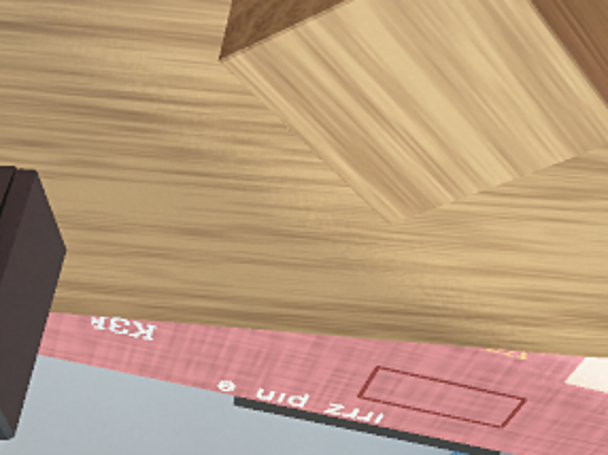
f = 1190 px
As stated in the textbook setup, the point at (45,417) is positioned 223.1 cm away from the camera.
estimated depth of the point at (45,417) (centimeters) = 223.1
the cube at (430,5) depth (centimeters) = 19
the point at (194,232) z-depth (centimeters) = 33.6
